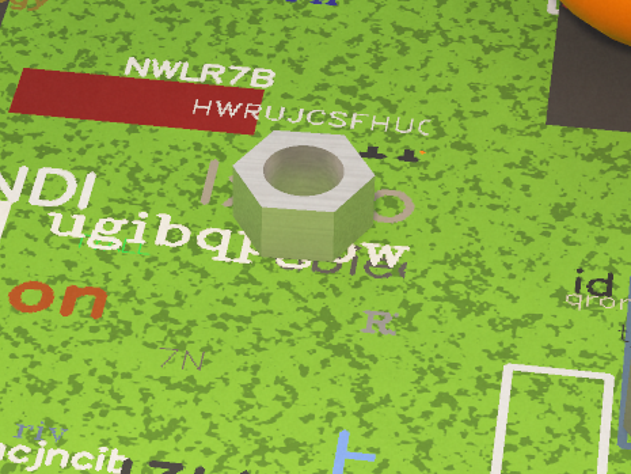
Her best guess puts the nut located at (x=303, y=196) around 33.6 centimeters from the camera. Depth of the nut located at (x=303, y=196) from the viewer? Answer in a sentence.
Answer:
I'd say 62.7 centimeters.
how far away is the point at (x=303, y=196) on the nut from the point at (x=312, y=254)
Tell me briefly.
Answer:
Approximately 1.3 centimeters.
